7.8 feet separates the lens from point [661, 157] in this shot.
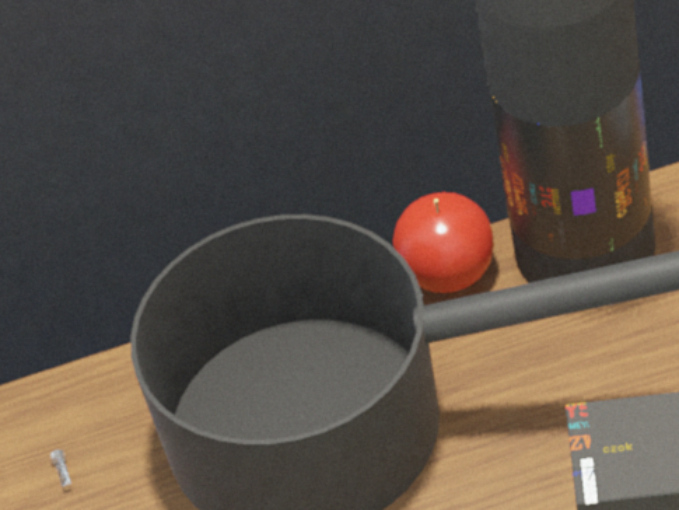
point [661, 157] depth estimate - 7.8 feet
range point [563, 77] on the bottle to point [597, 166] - 0.3 feet
